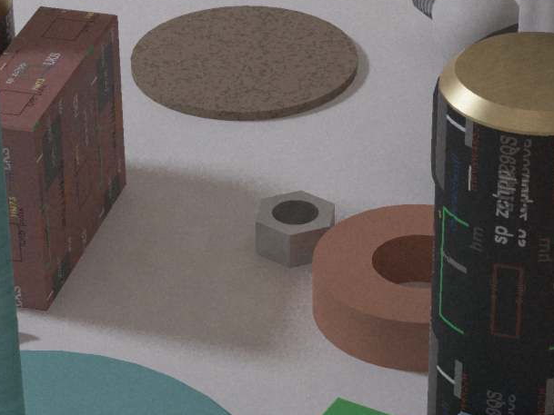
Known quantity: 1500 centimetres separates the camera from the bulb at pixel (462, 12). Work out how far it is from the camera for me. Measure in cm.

It looks closer to 83.8 centimetres, so I'd double-check that 1500 centimetres.

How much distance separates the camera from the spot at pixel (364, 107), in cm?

83.7 centimetres

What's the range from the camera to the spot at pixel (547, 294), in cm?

58.6 centimetres

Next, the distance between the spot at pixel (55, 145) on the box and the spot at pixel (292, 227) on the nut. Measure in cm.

8.9 centimetres

